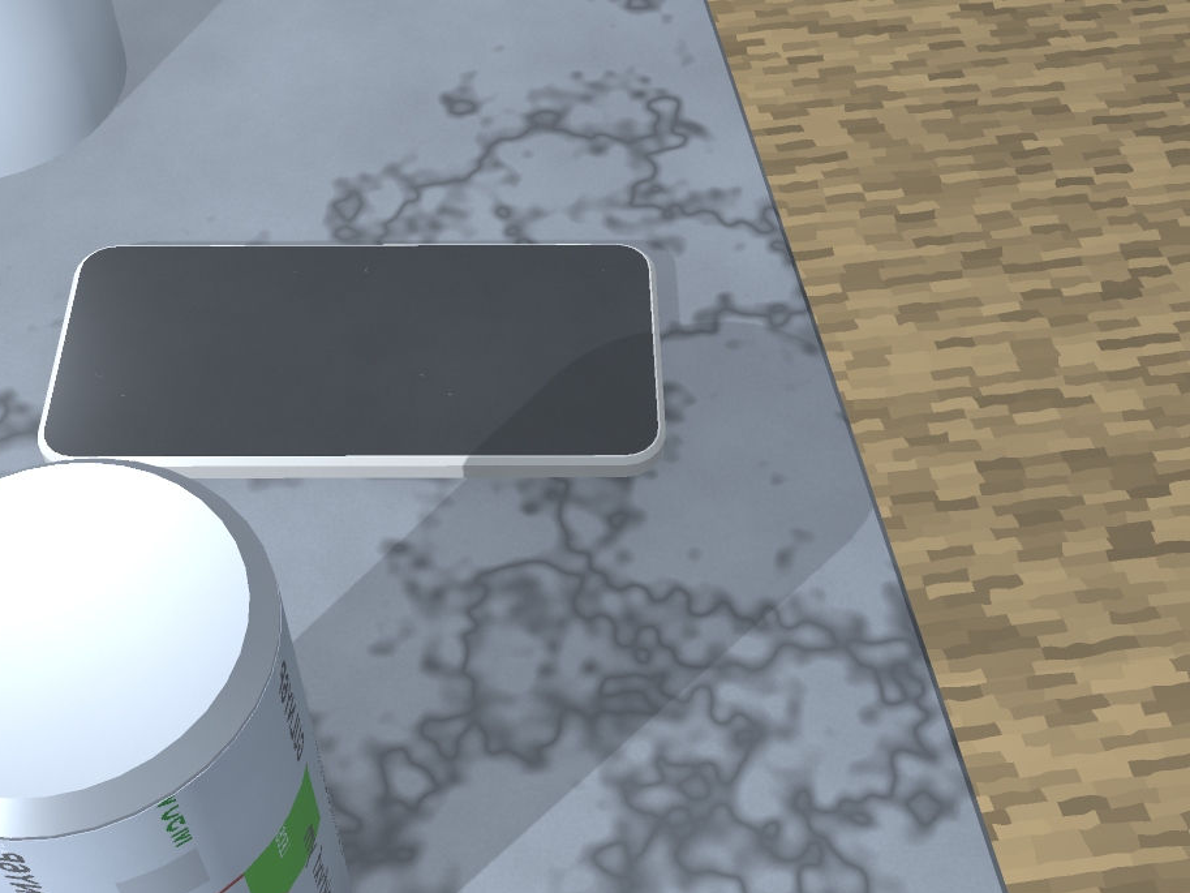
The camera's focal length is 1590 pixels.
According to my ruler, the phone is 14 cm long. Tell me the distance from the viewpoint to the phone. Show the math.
Physical span = 14.0 cm (as stated)
Edge pixels: (53, 362), (659, 360)
Span in the image = √((659 - 53)² + (362 - 360)²) = 606 px
Depth = focal length × physical span / span in the image = 1590 × 14.0 / 606 = 36.7 cm
